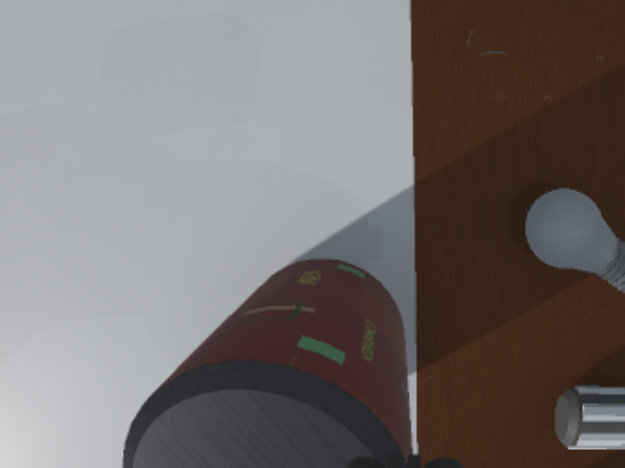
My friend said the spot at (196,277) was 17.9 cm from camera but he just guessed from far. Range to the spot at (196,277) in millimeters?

roughly 227 mm

